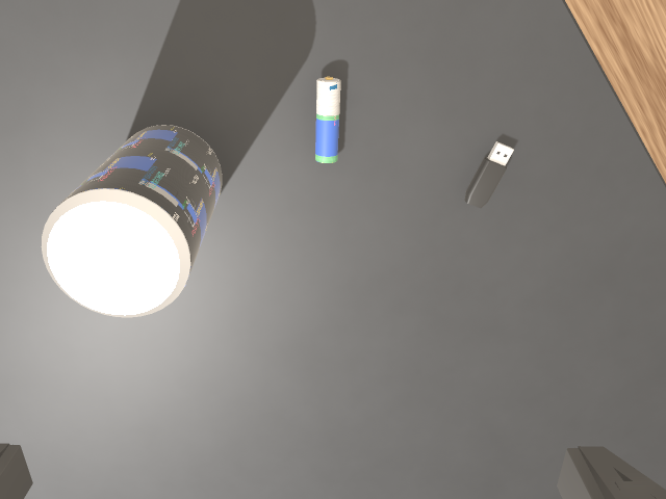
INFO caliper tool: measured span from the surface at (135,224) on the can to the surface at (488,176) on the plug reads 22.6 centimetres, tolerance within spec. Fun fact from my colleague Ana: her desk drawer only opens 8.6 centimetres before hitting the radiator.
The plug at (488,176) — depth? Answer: 35.9 centimetres
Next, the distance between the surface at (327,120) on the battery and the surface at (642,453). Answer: 42.1 centimetres
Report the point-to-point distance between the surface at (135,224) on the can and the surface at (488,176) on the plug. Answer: 22.6 centimetres
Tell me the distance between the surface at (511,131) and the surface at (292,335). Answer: 21.4 centimetres
